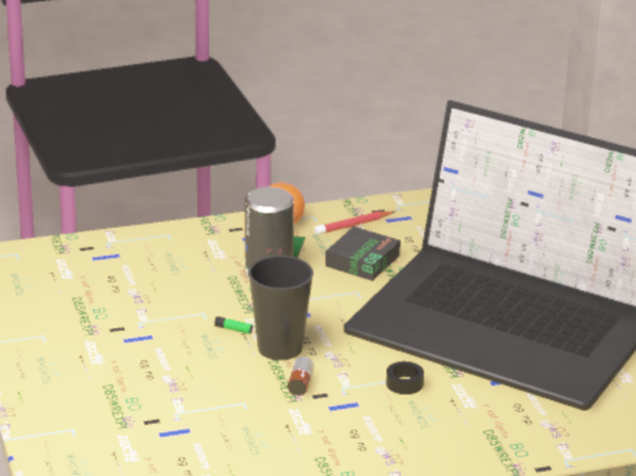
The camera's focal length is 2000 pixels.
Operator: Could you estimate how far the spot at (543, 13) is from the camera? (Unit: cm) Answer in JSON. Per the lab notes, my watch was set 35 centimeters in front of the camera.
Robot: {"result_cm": 544}
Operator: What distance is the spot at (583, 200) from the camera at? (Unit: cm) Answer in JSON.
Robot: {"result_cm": 265}
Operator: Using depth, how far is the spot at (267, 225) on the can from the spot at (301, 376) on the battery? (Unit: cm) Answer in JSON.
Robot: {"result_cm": 26}
